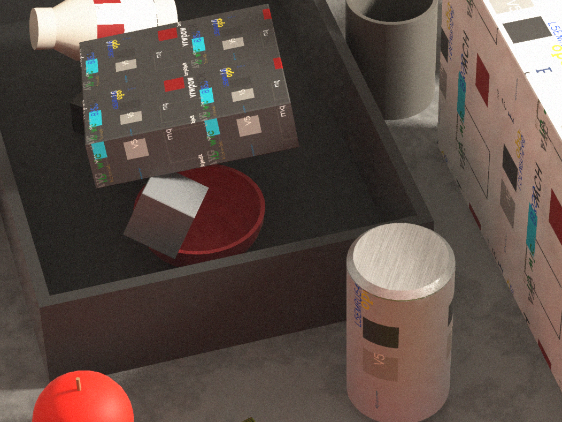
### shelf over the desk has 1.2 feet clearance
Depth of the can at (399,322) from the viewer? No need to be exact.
The can at (399,322) is at a depth of 4 feet.

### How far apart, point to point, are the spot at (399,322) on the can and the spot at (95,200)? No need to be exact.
Straight-line distance, the spot at (399,322) on the can to the spot at (95,200): 1 foot.

